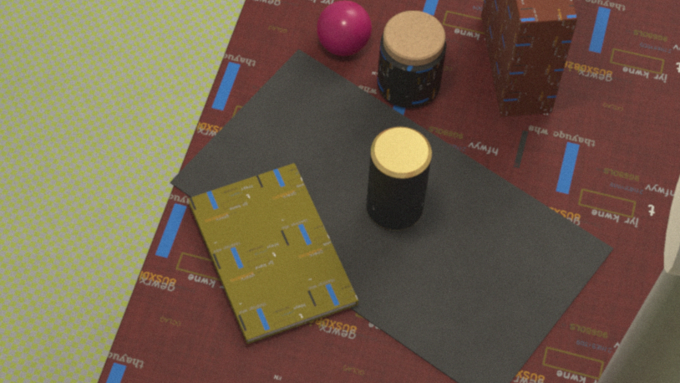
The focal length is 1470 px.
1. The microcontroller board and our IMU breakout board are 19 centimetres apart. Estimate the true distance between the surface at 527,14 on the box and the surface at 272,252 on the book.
39 centimetres
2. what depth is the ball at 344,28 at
176 centimetres
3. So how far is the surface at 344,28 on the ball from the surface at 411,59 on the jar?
11 centimetres
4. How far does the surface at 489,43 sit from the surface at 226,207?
39 centimetres
